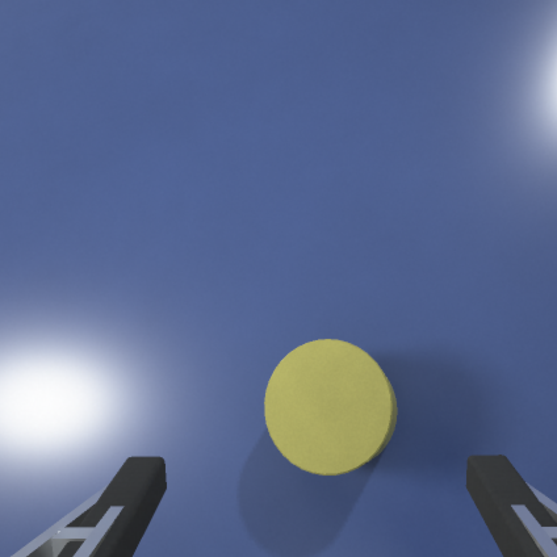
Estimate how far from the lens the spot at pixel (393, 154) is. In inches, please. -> 8 inches
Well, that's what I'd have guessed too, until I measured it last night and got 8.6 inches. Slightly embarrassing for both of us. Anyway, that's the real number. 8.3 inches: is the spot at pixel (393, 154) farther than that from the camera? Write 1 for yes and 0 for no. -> 1
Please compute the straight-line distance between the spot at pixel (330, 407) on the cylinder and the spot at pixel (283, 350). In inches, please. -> 2 inches
